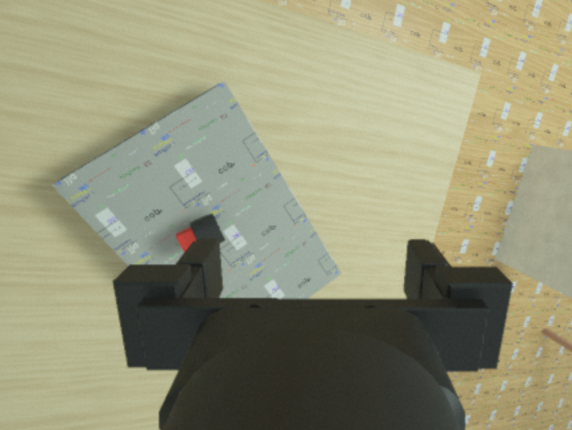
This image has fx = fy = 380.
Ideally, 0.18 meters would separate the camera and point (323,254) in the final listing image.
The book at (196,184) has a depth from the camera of 0.281 meters.
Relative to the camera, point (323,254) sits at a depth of 0.332 meters.
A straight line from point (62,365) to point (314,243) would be 0.219 meters long.
